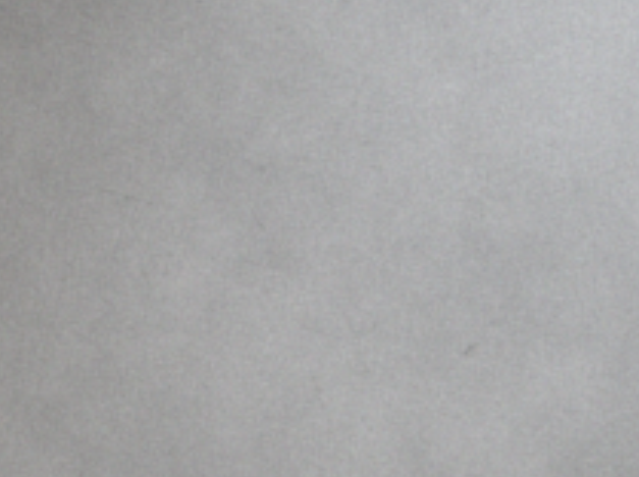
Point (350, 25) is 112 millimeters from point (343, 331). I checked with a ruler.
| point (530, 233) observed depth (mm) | 348 |
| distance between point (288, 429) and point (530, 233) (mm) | 118 |
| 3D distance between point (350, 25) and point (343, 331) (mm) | 112 |
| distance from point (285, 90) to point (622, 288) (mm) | 149 |
